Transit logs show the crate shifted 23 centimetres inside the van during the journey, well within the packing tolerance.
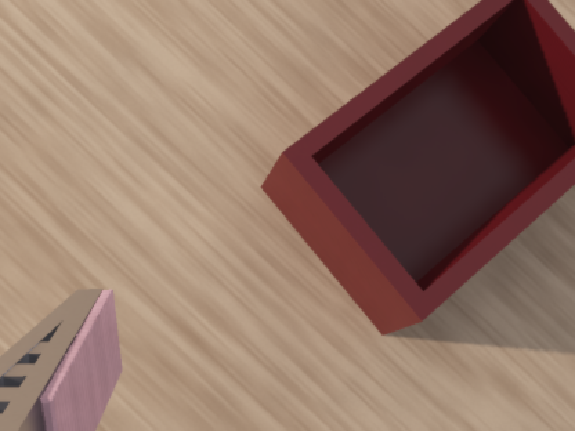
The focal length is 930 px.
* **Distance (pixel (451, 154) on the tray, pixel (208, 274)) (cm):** 10.2
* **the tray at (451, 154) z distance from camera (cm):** 34.6
